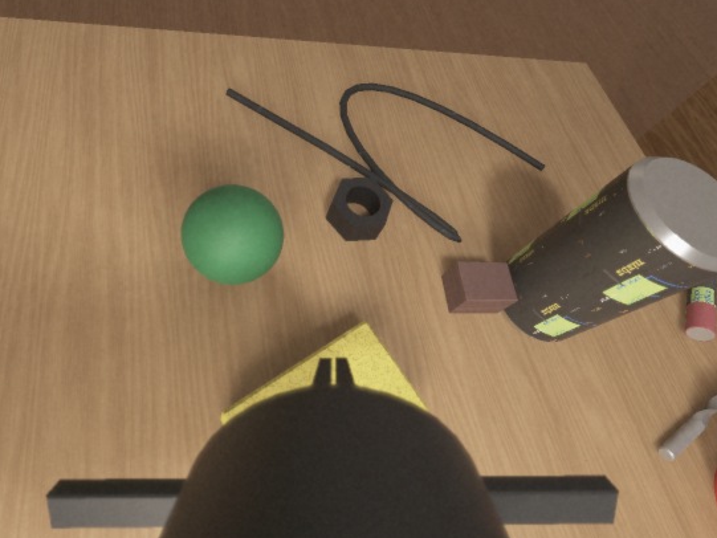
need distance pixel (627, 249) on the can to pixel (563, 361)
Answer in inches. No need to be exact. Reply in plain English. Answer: Just about 4 inches.
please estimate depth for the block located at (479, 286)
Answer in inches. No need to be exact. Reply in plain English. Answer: Looks like 11 inches.
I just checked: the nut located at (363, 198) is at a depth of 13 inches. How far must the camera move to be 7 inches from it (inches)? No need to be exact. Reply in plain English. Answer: That comes to 6 inches.
